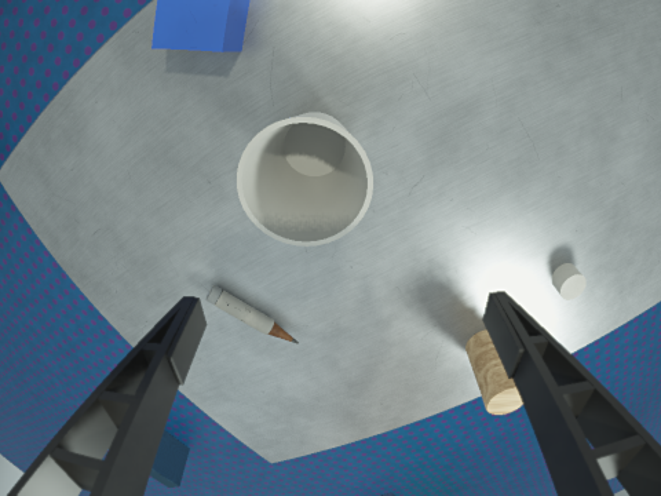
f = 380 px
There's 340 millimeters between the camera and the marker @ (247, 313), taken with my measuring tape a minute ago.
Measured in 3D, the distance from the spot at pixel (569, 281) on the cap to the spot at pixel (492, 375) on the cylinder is 115 millimeters.
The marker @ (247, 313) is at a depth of 340 millimeters.
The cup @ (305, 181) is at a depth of 278 millimeters.
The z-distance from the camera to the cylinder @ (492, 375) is 314 millimeters.
